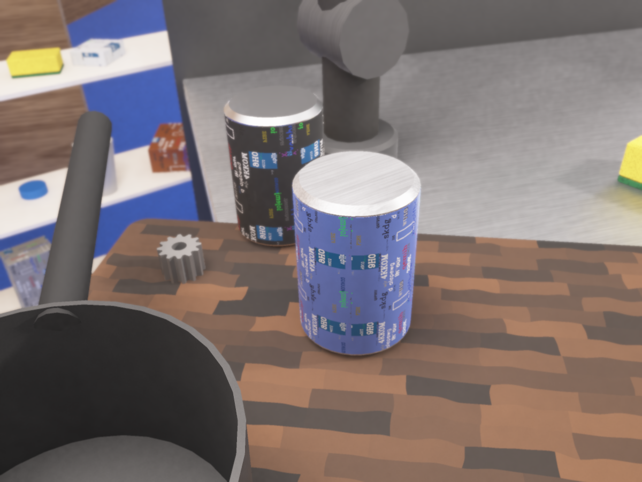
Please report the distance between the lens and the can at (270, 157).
That's 17 in.
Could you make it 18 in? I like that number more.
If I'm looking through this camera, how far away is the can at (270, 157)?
Its depth is about 17 in.
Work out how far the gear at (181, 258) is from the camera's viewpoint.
I'd estimate 17.1 in.
